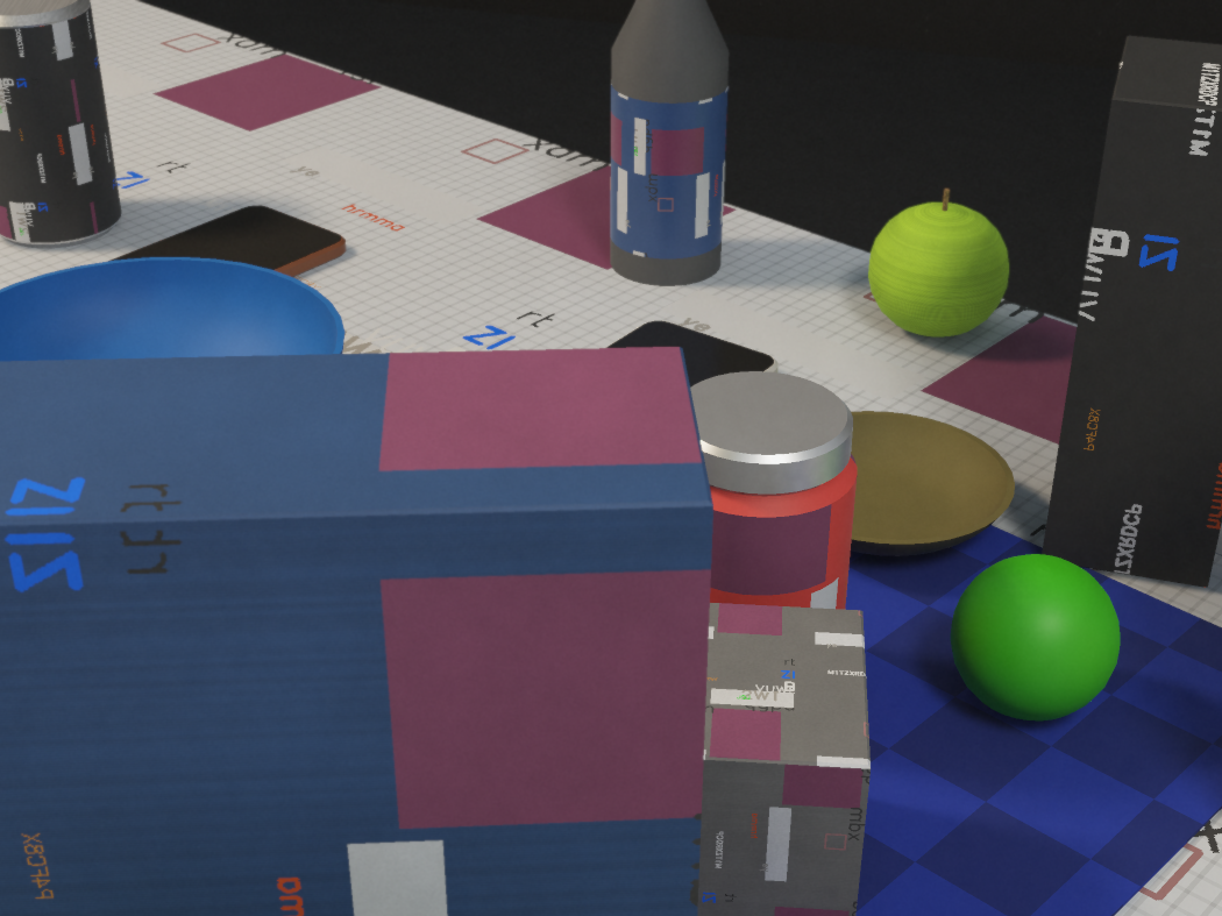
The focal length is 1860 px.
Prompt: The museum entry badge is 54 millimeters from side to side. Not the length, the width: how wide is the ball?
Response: 55 millimeters.

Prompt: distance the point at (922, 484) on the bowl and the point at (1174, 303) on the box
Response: 145 millimeters.

